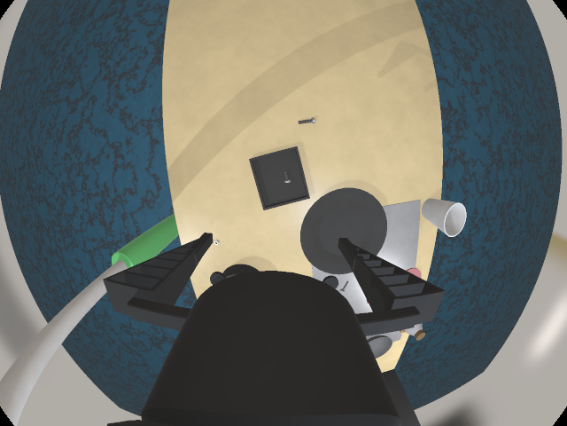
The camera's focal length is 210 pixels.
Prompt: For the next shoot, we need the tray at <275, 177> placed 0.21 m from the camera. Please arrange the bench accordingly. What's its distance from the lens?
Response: 0.44 m

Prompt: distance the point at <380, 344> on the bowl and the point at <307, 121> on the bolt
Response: 0.727 m

